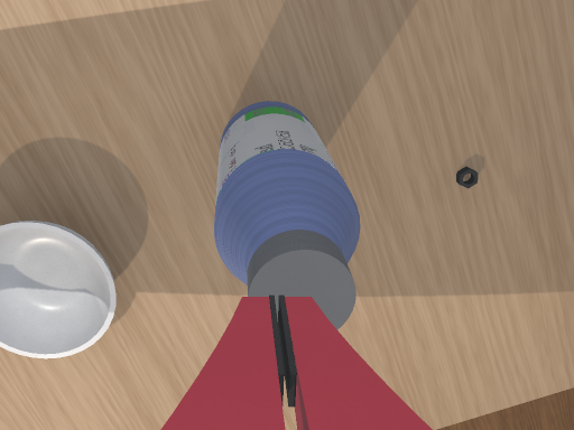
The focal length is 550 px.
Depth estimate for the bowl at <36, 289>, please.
30 cm

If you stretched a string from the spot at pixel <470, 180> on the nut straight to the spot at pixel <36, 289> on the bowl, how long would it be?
25 cm

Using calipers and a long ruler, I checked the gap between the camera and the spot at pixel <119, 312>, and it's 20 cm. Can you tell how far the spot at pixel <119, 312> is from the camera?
20 cm

